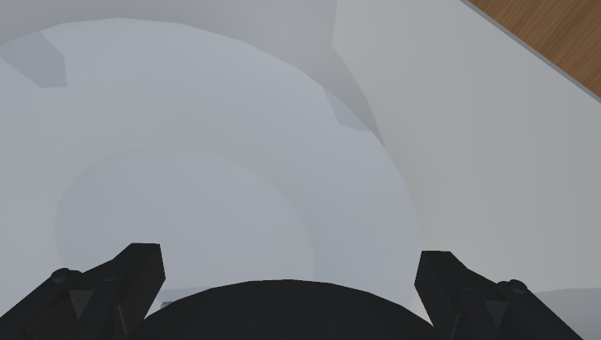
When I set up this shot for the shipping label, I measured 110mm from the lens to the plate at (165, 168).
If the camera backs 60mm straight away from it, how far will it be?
170mm
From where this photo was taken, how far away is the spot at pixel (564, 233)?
roughly 122mm
